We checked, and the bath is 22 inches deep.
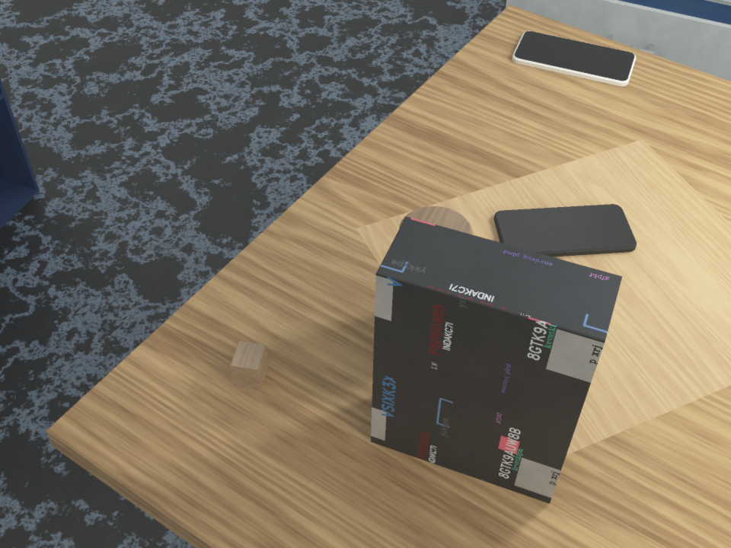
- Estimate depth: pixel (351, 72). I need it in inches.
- 87.7 inches
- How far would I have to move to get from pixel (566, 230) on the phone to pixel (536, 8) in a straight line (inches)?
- 44.2 inches
